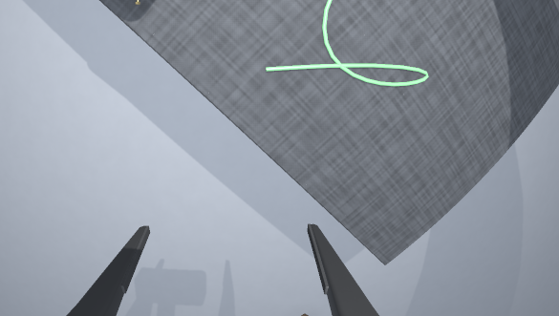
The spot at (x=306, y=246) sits 134.4 centimetres from the camera.
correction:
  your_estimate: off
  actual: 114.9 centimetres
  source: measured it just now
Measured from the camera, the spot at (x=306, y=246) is 114.9 centimetres away.
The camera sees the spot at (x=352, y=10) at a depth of 28.1 centimetres.
